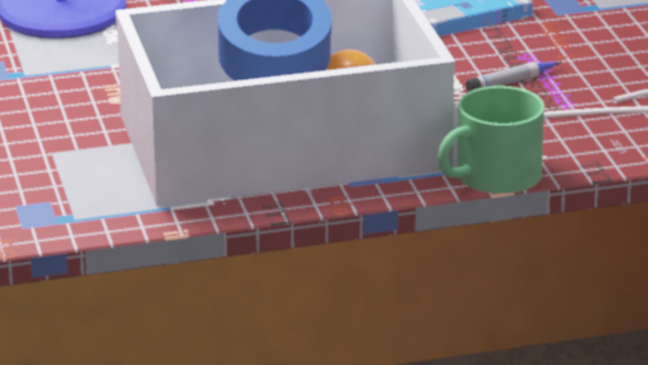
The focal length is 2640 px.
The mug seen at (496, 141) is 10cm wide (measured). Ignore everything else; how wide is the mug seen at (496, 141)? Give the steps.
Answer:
True size = 10.0 cm, as given
Answer: 10.0 cm
